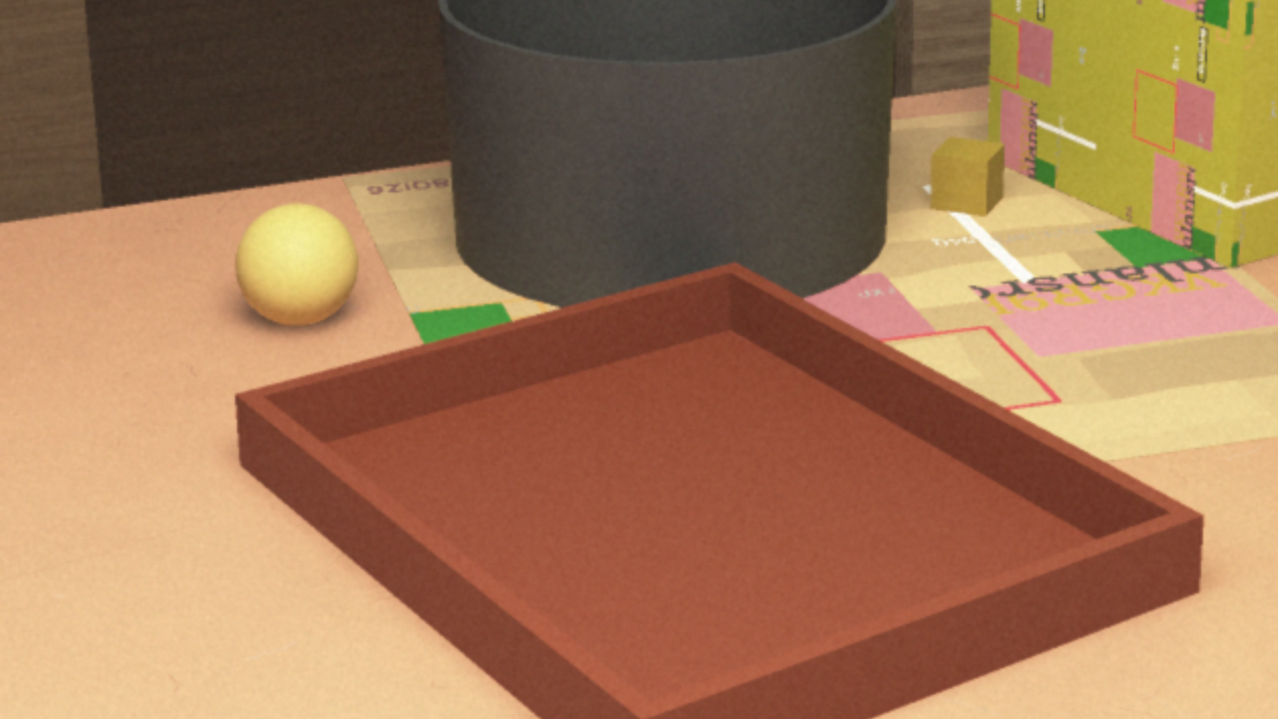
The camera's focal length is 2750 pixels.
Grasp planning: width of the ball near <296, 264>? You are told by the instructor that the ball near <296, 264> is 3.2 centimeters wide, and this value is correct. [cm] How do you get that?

Physical span: about 3.2 cm (as stated)
So the width is 3.2 cm.
